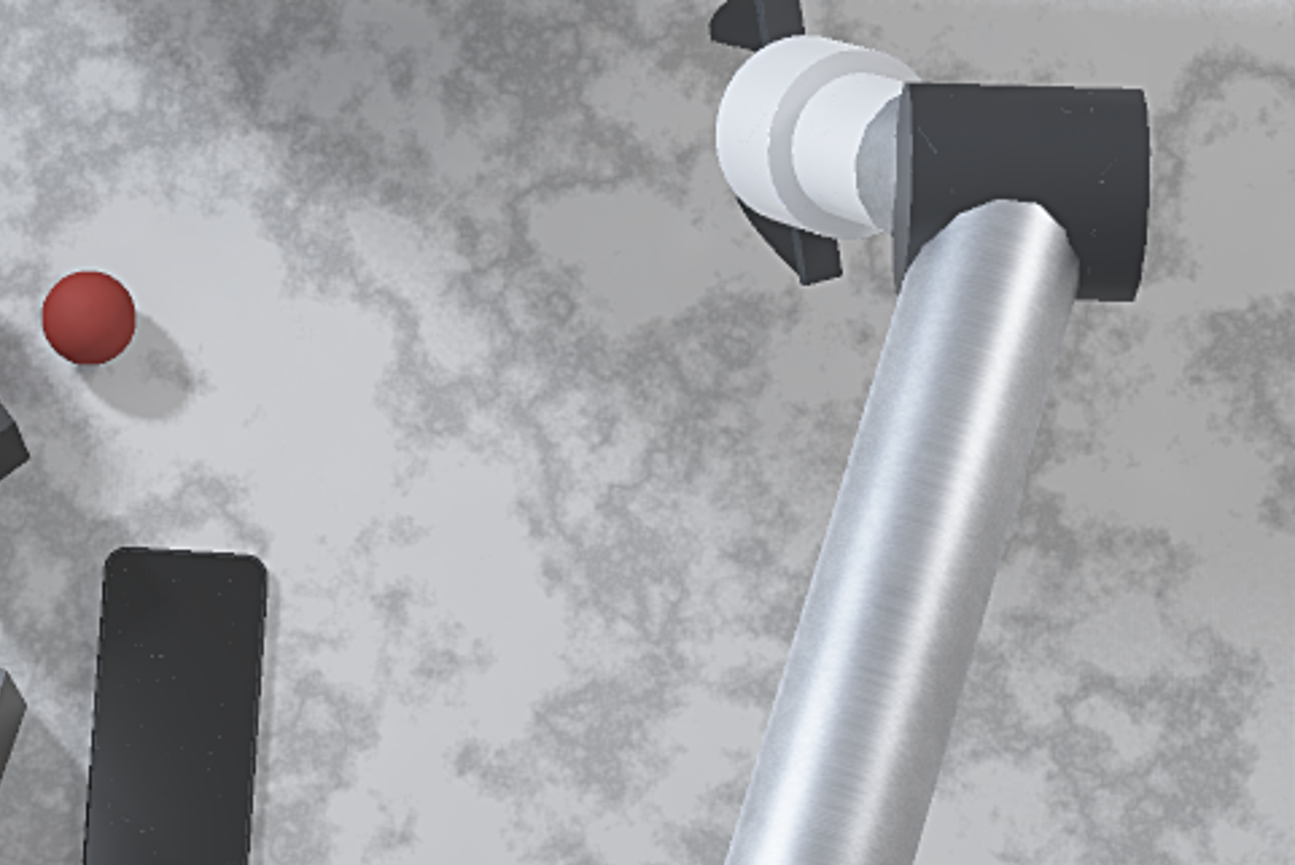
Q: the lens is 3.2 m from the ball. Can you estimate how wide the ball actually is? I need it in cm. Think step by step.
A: Distance = 320.0 cm (given)
Opposite edges: (47, 339), (129, 298)
Size in the image = sqrt((129 - 47)**2 + (339 - 298)**2) = 92 px
Focal length ~ 5190 px
Actual size = distance * size in the image / focal length = 320.0 * 92 / 5190 = 5.7 cm
